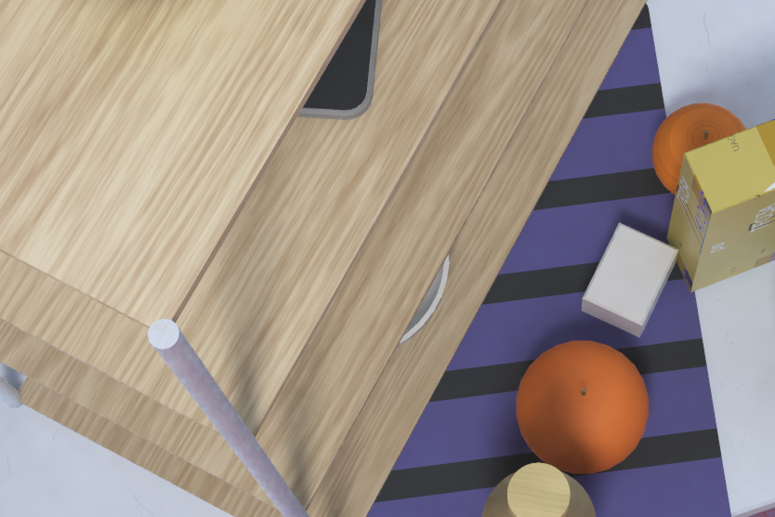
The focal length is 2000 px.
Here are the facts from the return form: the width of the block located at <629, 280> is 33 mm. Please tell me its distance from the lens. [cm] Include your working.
Actual span = 3.3 cm (from the question)
Opposite edges: (599, 265), (660, 294)
Span in pixels = √((660 - 599)² + (294 - 265)²) = 68 px
Depth = focal length × actual span / span in pixels = 2000 × 3.3 / 68 = 97.1 cm
